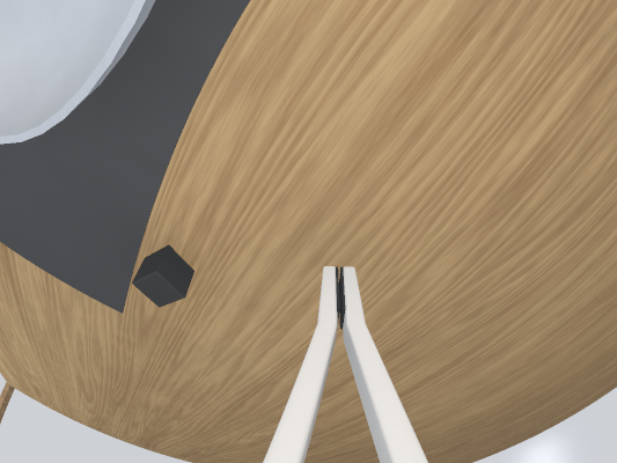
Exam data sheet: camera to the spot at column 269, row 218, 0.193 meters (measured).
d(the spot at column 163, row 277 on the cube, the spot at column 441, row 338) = 0.247 meters
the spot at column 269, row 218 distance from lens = 0.193 meters
